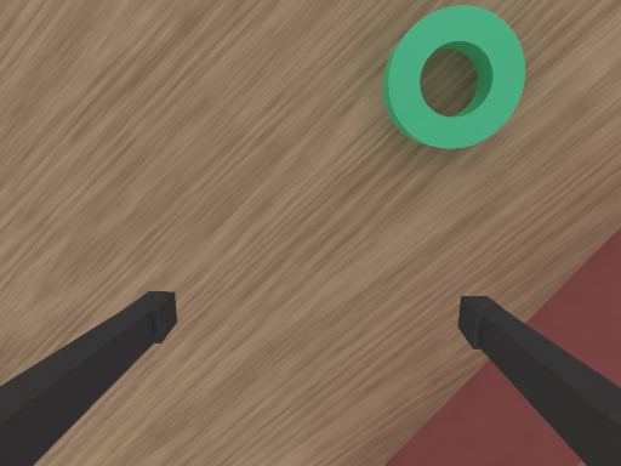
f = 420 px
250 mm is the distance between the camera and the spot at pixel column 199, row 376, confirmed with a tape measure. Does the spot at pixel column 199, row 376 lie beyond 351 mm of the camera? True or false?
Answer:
False.
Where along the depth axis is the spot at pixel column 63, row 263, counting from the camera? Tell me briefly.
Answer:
Depth: 234 mm.
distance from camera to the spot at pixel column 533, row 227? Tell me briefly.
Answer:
220 mm from the camera.
